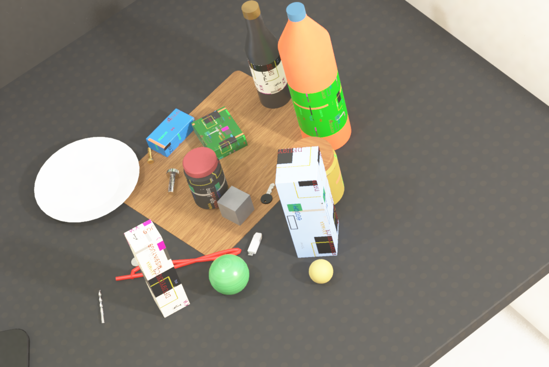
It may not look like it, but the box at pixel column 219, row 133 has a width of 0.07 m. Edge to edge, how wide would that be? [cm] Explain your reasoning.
Actual size = 7.0 cm (given)
So the width is 7.0 cm.
